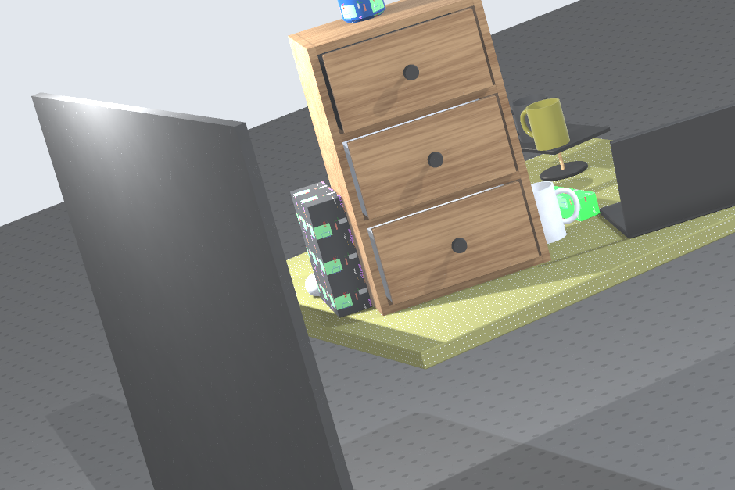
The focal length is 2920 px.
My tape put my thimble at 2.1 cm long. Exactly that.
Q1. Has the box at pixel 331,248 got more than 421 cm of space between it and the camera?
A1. yes

